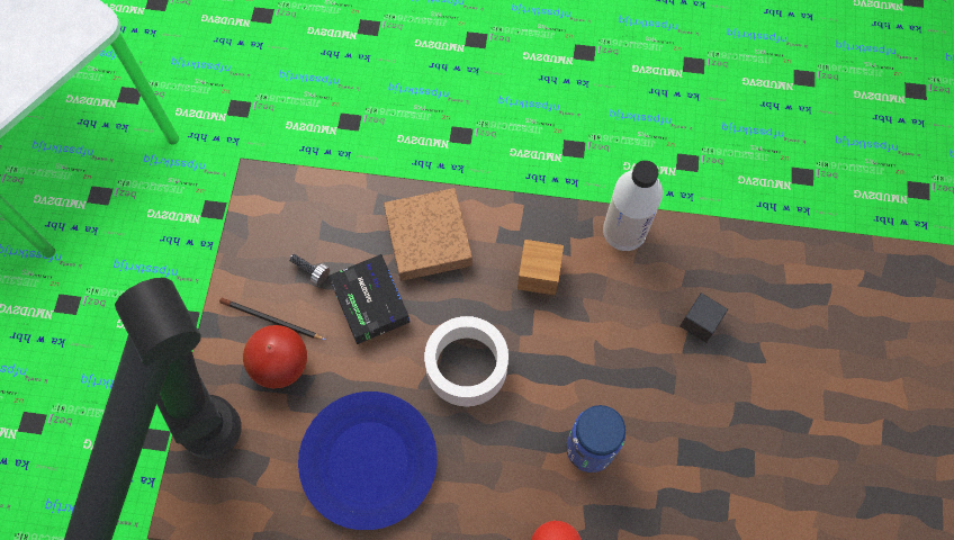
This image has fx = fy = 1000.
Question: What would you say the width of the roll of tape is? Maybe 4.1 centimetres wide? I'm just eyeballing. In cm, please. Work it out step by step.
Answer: Distance ≈ 122.2 cm
Edges: (425, 361), (507, 361)
Apparent size = 507 - 425 = 82 px
True size = distance * apparent size / focal length = 122.2 * 82 / 1000 = 10.0 cm
